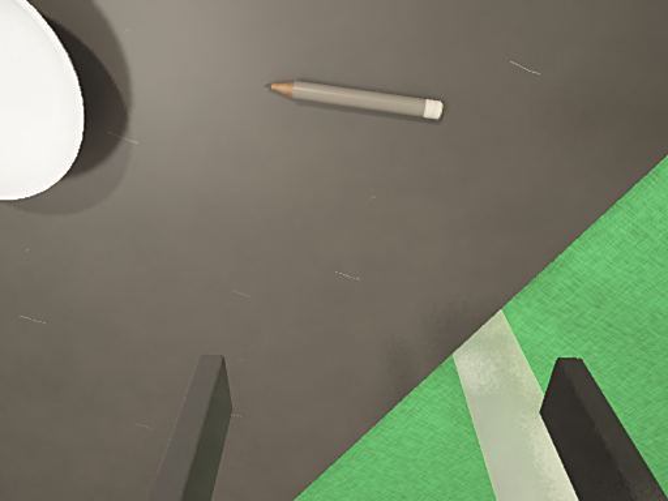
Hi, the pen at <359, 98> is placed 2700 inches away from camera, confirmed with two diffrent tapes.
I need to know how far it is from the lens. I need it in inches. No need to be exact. That 2700 inches doesn't fit this picture. I'd estimate 10 inches.
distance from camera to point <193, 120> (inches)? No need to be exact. Depth: 10 inches.
